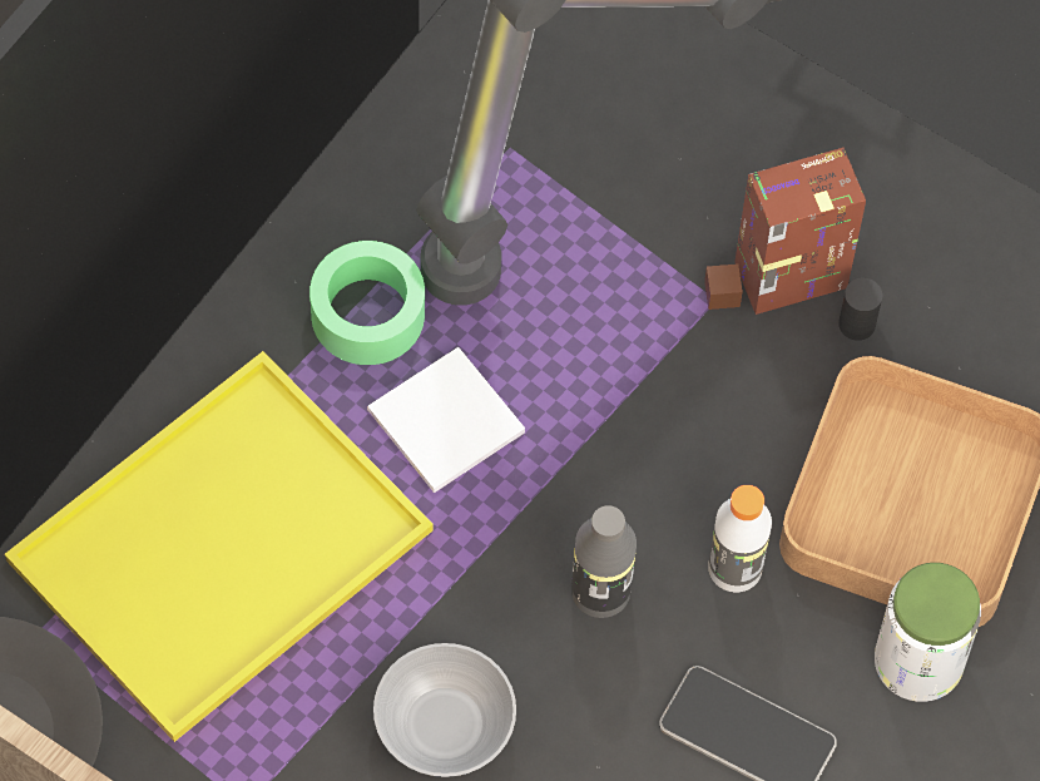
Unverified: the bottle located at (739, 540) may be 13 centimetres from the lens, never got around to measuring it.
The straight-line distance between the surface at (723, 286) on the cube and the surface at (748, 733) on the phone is 45 centimetres.
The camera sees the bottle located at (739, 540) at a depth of 353 centimetres.
